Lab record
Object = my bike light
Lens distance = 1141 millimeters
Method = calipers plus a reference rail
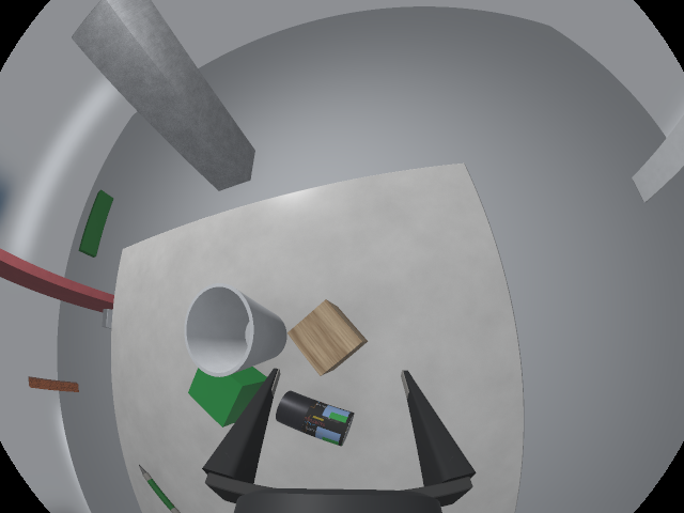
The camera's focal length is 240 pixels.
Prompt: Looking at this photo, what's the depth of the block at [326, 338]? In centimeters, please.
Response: It's roughly 17.6 cm from the lens.

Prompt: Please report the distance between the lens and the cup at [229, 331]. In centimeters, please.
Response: Looks like 20.9 cm.

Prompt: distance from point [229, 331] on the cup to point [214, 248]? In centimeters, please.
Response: About 12.4 cm apart.

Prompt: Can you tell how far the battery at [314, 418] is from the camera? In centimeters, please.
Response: Somewhere near 16.4 cm.

